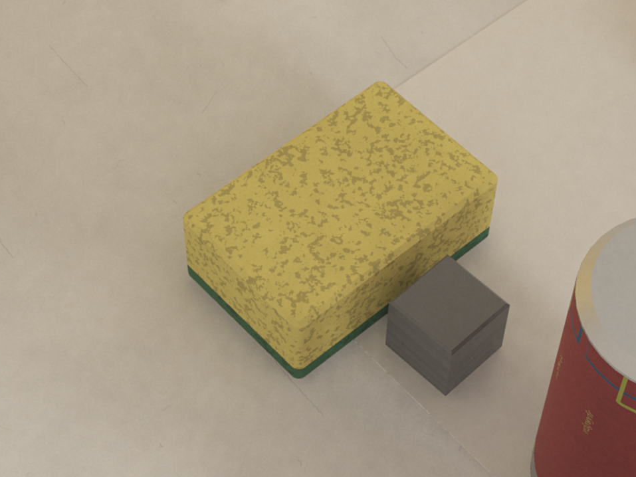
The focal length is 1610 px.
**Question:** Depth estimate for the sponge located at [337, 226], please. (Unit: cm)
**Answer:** 59.3 cm.

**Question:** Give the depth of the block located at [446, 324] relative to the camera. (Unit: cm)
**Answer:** 57.7 cm.

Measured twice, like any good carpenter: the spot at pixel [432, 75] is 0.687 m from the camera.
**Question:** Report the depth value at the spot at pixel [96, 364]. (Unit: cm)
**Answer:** 60.3 cm.

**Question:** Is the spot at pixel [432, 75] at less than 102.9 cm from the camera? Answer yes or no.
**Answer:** Yes.

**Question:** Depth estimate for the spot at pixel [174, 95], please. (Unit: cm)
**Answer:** 68 cm.

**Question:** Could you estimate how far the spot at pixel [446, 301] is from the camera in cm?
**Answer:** 58.3 cm.

